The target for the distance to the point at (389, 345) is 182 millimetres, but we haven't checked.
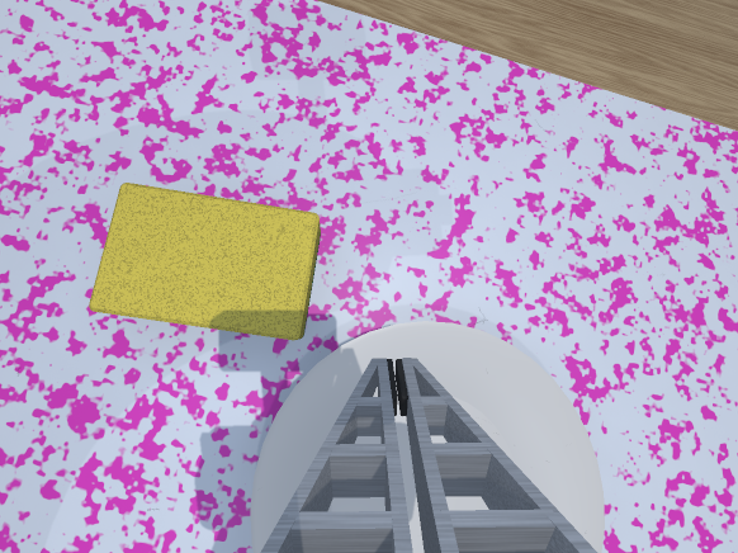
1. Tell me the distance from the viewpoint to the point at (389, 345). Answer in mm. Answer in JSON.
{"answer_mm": 215}
